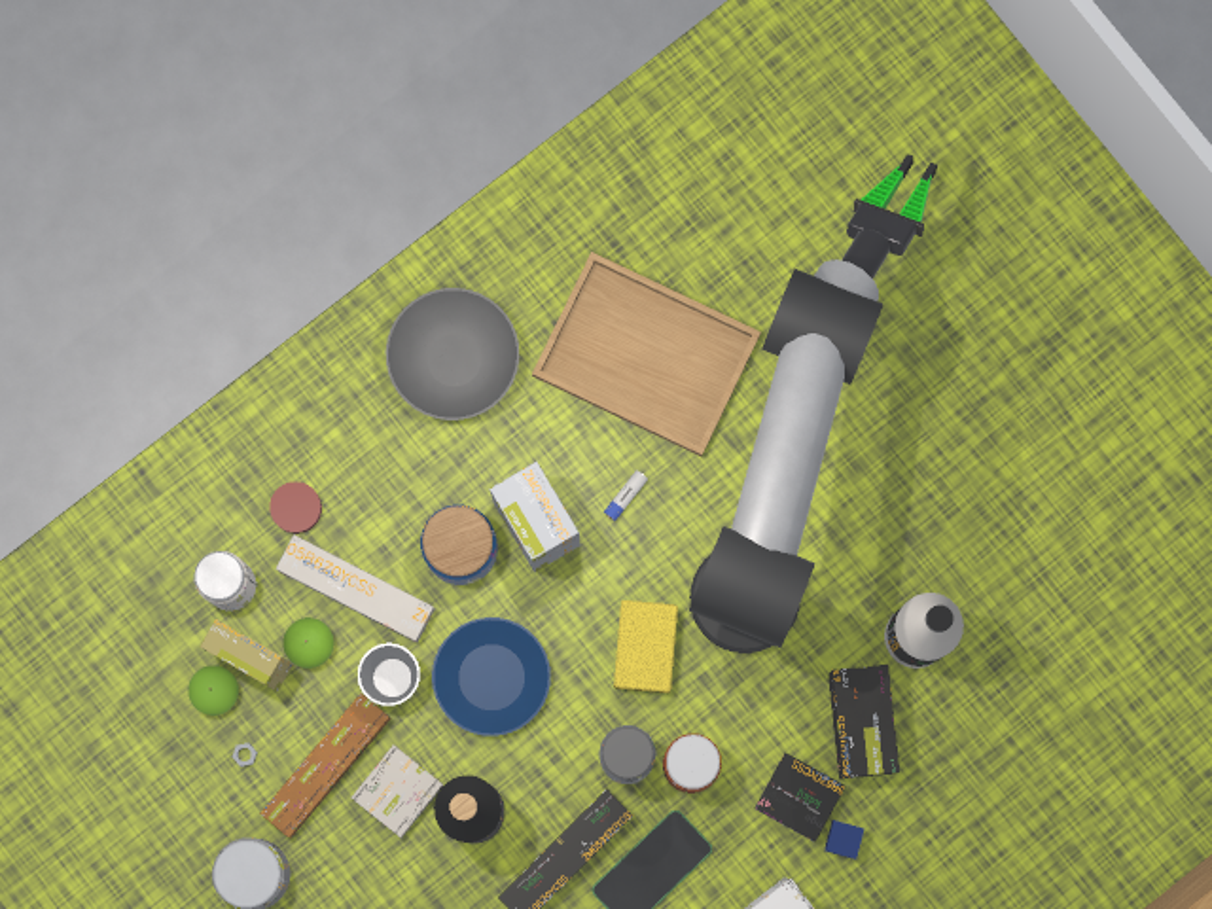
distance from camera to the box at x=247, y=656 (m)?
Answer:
Seen from the camera, the box at x=247, y=656 lies at a depth of 4.02 metres.
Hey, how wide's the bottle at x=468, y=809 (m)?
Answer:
The bottle at x=468, y=809 has a width of 0.08 metres.
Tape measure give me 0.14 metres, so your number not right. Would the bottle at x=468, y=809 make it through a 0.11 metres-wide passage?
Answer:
no
